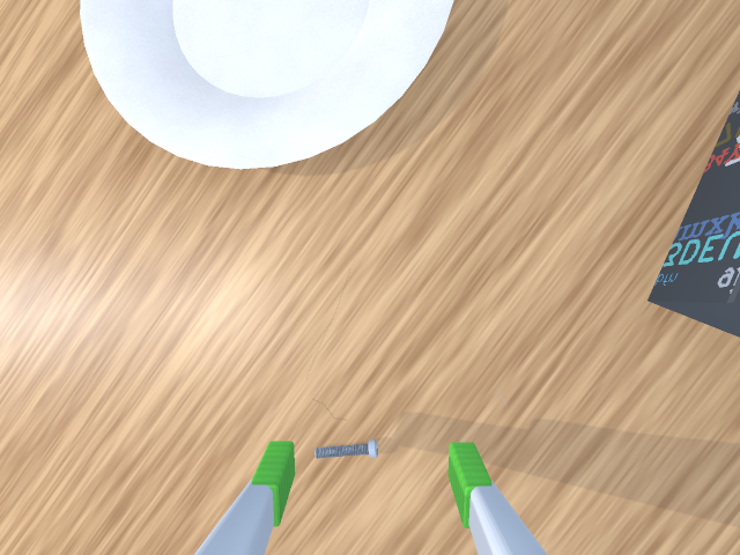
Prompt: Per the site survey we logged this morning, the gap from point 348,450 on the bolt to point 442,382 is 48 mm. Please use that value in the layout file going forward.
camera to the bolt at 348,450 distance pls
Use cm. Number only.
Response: 14.1

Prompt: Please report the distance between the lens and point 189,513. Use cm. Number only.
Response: 15.3

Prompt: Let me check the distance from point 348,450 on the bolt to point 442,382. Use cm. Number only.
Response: 4.8

